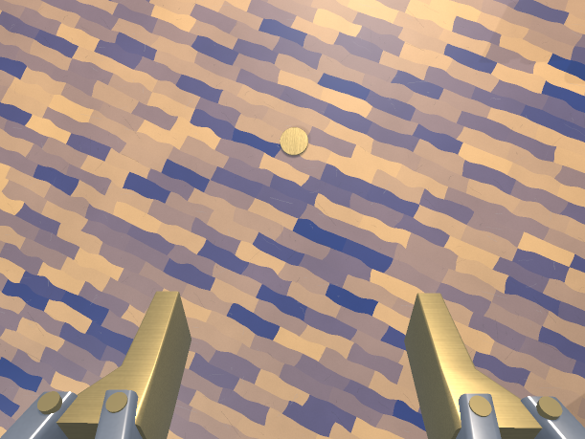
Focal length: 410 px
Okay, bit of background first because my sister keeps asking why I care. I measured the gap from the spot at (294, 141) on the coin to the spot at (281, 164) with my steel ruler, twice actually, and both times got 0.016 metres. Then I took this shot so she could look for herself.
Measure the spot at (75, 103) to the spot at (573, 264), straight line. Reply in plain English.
0.315 metres
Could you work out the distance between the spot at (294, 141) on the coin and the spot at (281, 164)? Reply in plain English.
0.016 metres, as you mentioned.
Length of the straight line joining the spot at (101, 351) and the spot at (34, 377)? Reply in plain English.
I get 0.044 metres.
